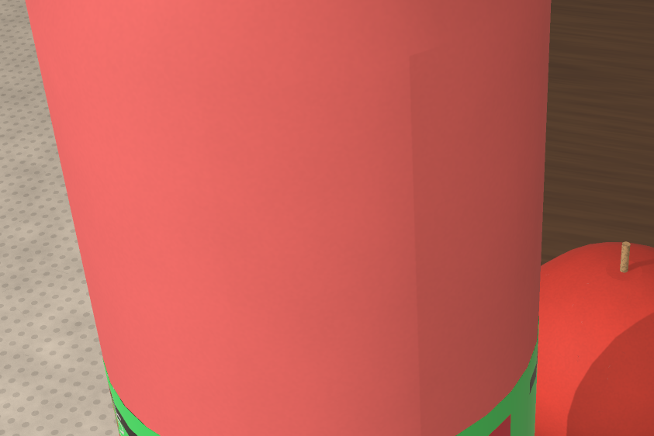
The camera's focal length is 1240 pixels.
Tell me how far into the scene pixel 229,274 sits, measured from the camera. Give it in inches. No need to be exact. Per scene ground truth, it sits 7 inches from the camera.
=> 7 inches
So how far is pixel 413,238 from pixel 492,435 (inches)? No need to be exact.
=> 2 inches
